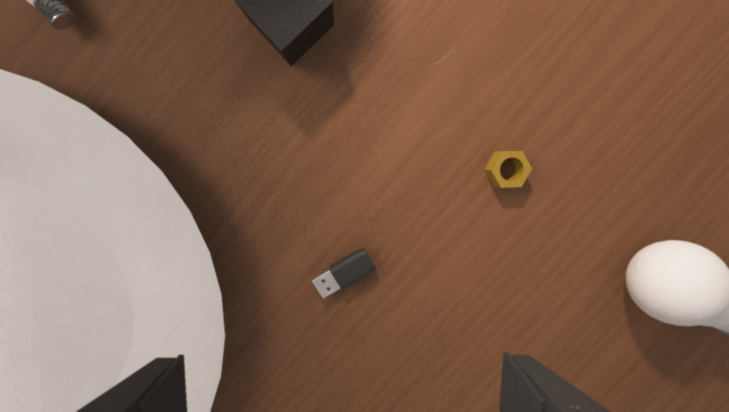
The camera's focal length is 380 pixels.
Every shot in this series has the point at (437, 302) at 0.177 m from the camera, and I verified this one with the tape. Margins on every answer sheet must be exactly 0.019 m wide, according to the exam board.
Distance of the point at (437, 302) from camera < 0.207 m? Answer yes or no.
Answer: yes
